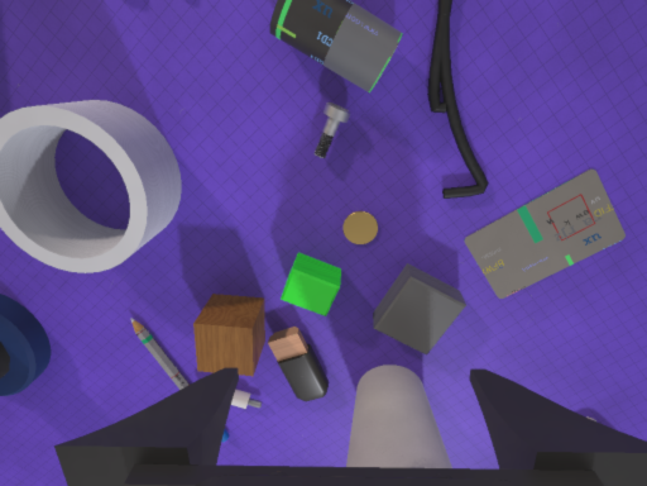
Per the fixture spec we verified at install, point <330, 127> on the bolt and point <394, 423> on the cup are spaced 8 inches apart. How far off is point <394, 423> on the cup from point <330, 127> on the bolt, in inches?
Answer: Based on your figure, 8 inches.
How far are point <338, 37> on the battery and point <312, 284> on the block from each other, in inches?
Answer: It comes to 6 inches.
